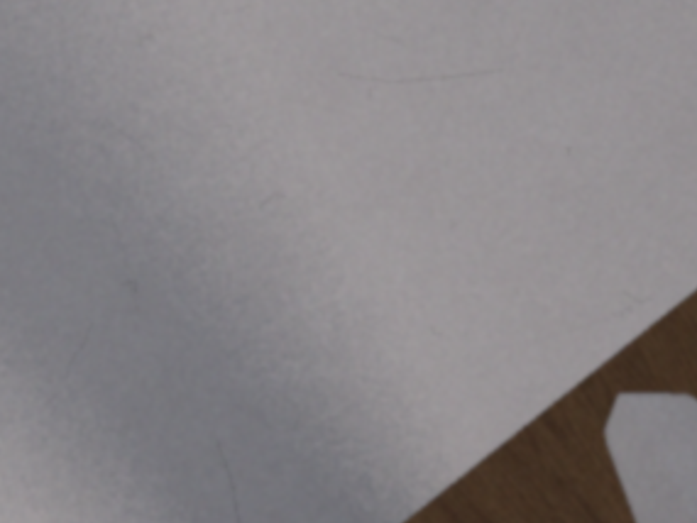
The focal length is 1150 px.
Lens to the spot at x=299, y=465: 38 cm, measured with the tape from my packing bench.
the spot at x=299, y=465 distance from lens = 38 cm
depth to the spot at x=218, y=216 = 34.4 cm
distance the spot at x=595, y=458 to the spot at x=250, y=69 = 102.3 cm
